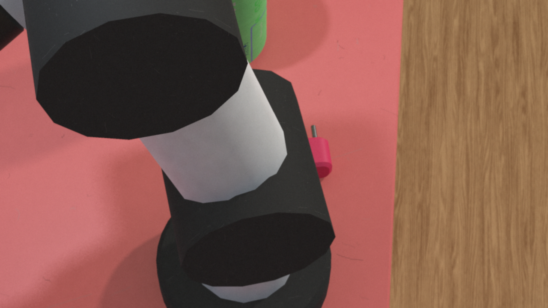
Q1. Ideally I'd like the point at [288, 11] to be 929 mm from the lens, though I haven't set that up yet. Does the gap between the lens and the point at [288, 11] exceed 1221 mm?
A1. no

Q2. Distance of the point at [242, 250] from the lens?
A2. 719 mm

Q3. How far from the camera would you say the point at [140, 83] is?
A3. 538 mm

